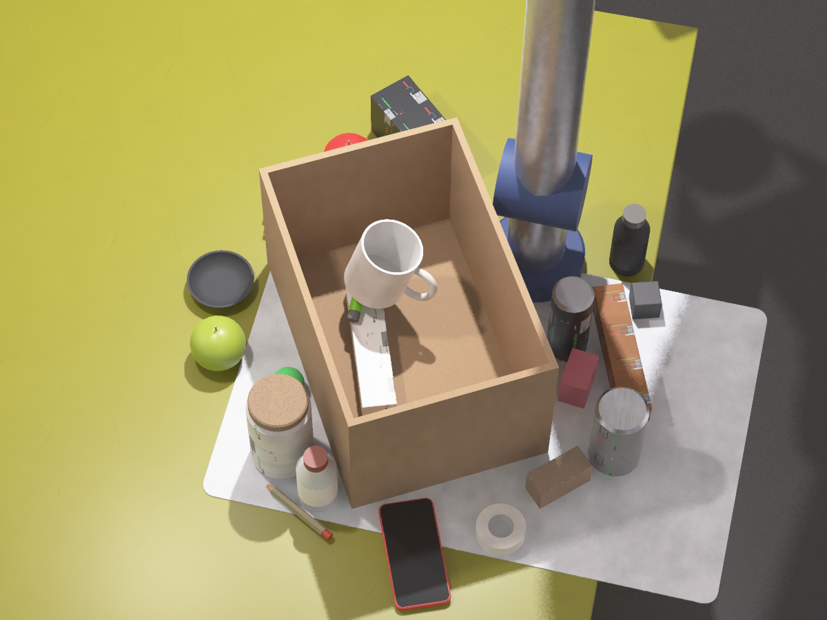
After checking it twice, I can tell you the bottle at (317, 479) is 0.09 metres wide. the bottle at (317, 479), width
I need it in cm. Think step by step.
True span: about 9.0 cm (from the question)
So the width is 9.0 cm.
